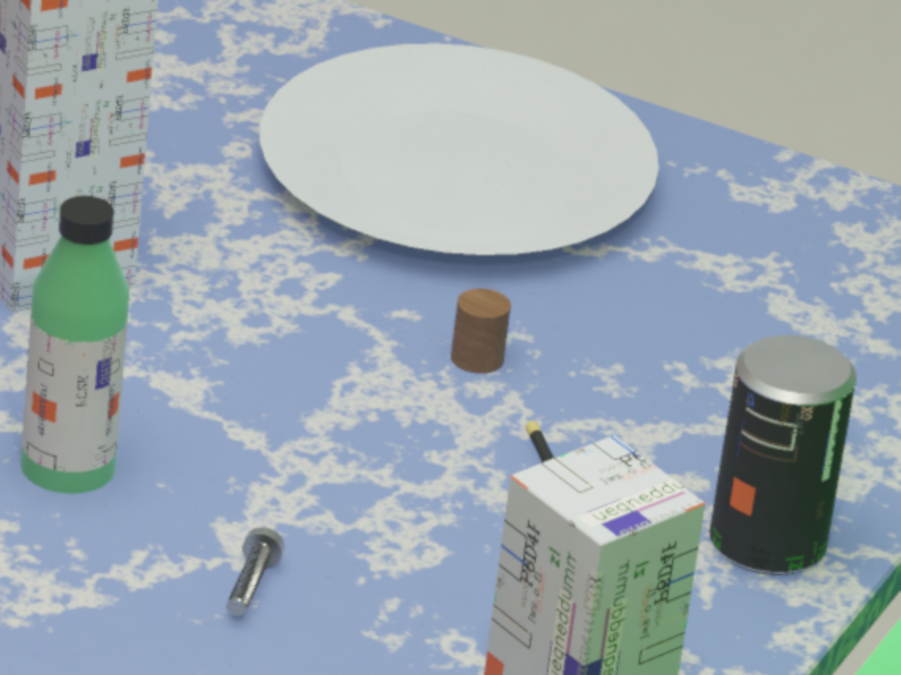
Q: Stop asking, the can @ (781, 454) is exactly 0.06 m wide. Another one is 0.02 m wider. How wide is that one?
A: 0.08 m
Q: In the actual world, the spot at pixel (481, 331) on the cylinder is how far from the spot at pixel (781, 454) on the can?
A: 0.23 m
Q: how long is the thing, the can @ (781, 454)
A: 0.12 m
